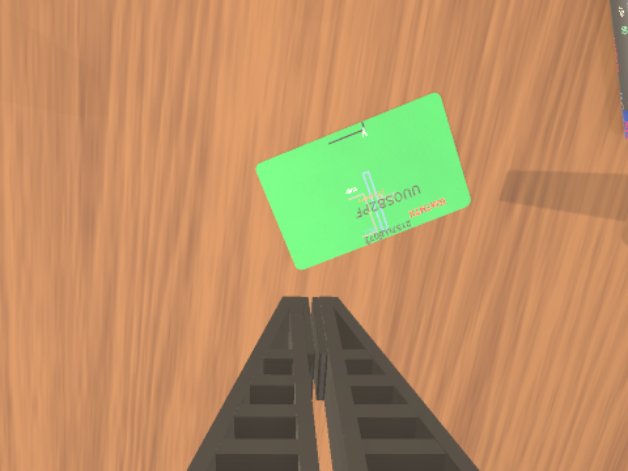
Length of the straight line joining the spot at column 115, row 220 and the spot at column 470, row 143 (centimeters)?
16.3 centimetres
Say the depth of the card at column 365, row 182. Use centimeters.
22.5 centimetres
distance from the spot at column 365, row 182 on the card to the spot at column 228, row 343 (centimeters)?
10.2 centimetres
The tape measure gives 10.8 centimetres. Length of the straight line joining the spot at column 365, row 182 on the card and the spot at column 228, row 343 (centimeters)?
10.8 centimetres
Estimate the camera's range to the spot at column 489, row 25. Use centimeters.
22.5 centimetres
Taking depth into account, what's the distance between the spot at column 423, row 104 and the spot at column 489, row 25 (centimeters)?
4.3 centimetres
